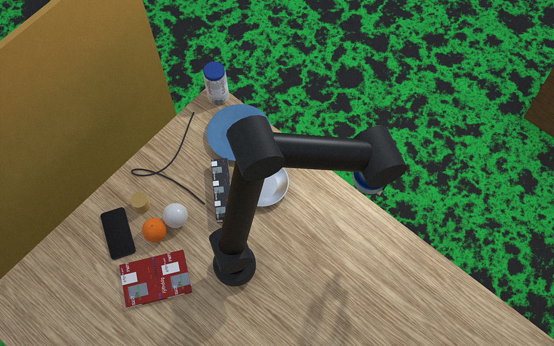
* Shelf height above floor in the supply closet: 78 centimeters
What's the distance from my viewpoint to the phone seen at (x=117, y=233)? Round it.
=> 195 centimeters
